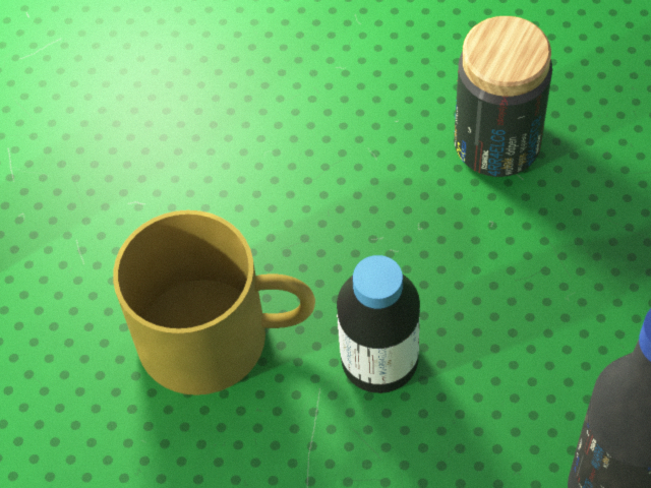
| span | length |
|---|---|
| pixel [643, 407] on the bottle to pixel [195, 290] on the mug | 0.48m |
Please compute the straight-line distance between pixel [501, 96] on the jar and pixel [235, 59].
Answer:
0.327m.
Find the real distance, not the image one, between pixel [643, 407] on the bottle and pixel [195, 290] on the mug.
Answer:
0.48m.
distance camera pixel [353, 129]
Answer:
1.441m.
